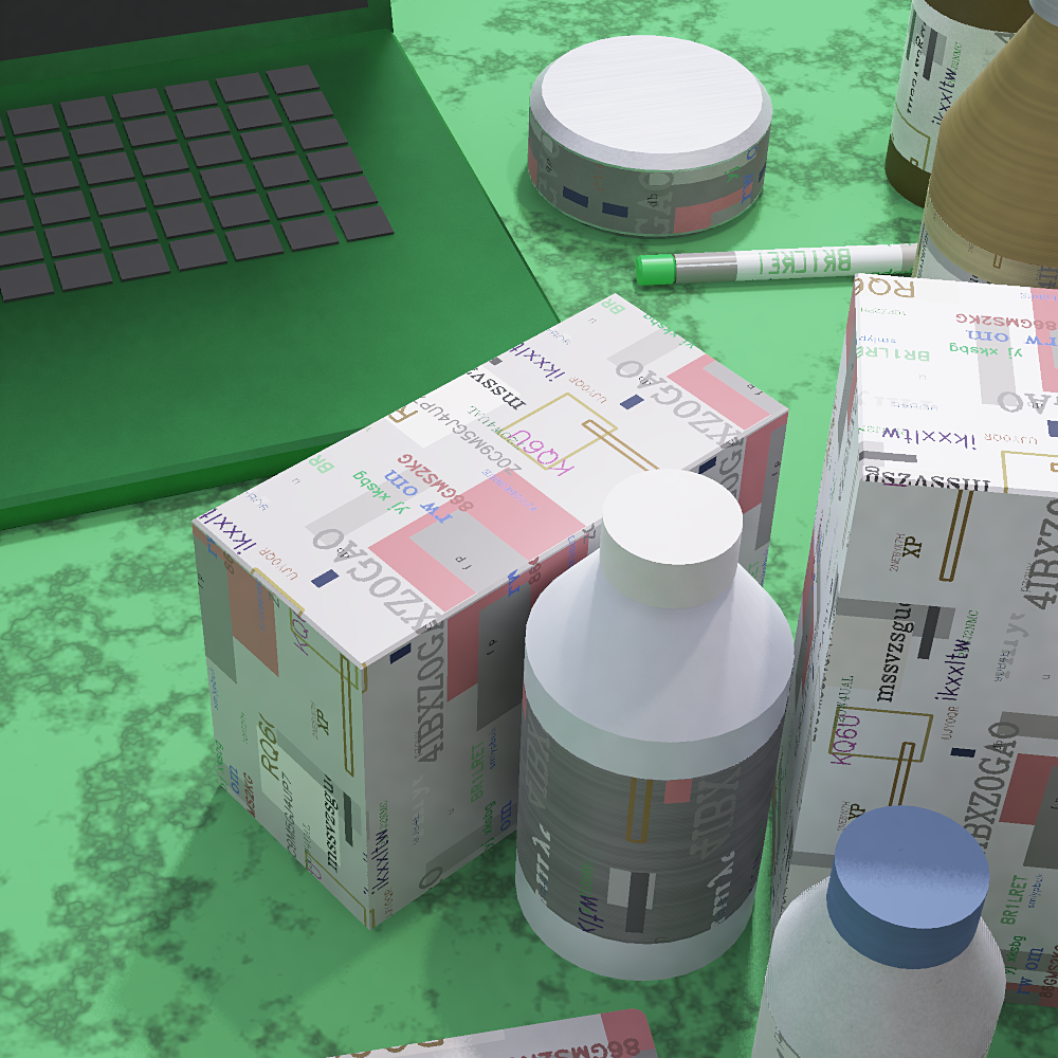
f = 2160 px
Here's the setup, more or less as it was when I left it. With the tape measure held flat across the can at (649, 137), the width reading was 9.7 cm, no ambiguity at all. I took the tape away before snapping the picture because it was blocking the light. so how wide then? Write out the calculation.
Actual span = 9.7 cm (as stated)
Answer: 9.7 cm
